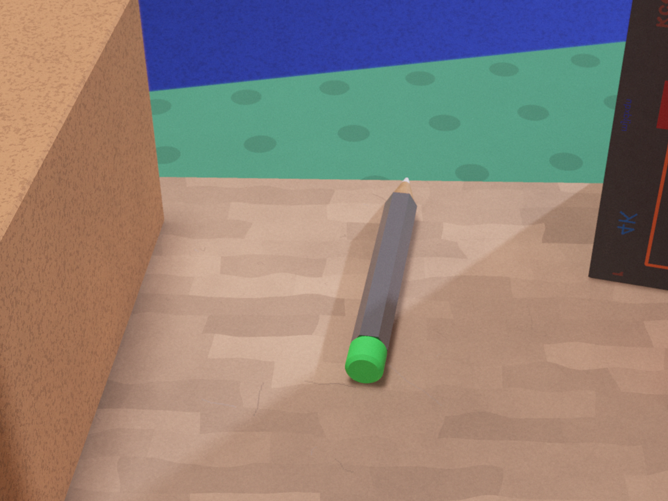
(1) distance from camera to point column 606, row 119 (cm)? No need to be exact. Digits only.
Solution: 41
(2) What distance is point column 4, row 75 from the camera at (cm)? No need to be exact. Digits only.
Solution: 27
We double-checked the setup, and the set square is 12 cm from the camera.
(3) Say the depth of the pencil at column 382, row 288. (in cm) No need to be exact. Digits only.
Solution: 32
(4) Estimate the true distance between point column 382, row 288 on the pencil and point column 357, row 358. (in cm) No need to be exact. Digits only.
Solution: 3
